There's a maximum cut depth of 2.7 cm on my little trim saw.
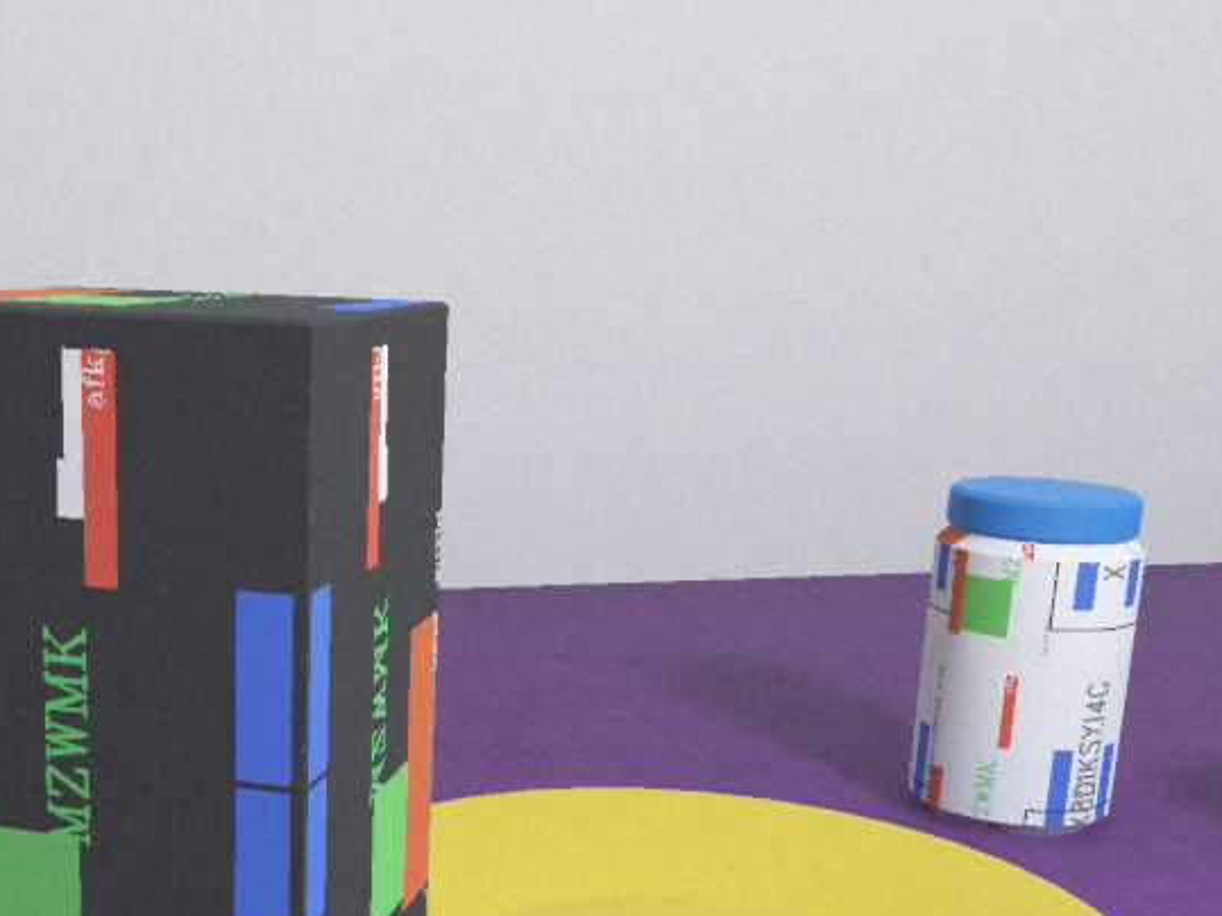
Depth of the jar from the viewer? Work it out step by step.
Physical size ≈ 6.9 cm
Edge pixels: (923, 644), (1128, 667)
Size in pixels = √((1128 - 923)² + (667 - 644)²) = 206 px
Focal length ≈ 1740 px
Distance = focal length · physical size / size in pixels = 1740 · 6.9 / 206 = 58.3 cm
